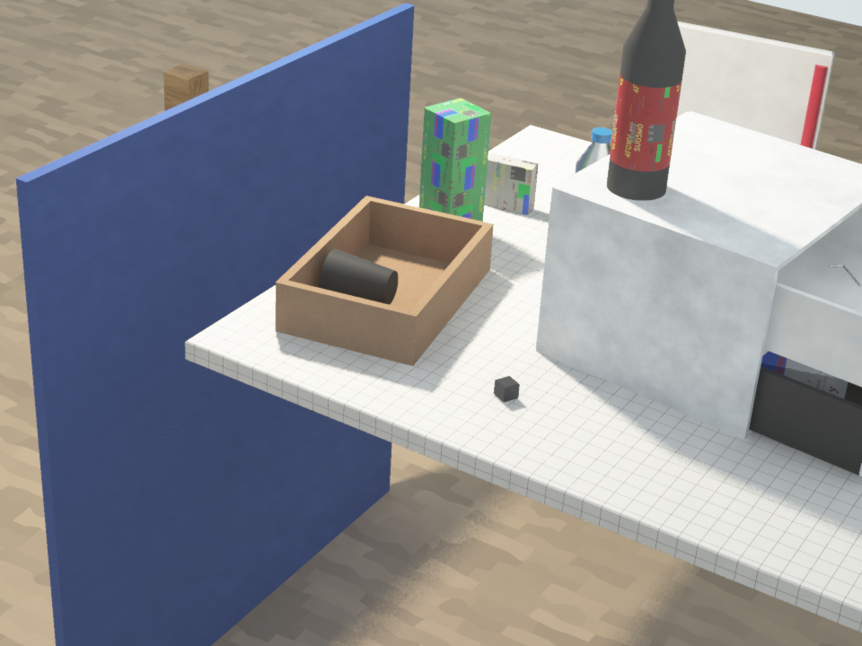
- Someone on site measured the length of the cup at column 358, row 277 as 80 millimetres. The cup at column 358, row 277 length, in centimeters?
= 8
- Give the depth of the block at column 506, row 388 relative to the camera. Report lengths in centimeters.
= 149
